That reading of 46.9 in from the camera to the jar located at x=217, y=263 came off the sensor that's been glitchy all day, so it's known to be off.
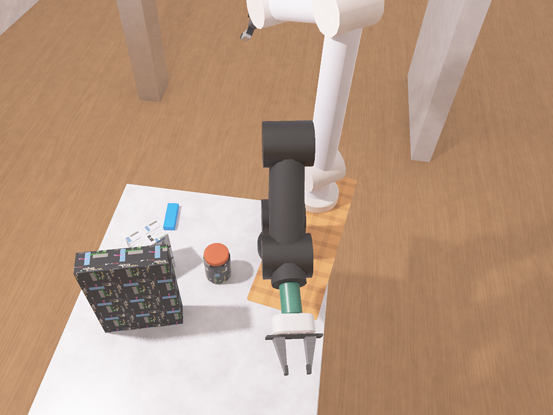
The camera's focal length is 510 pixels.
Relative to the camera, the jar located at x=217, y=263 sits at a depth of 53 in.
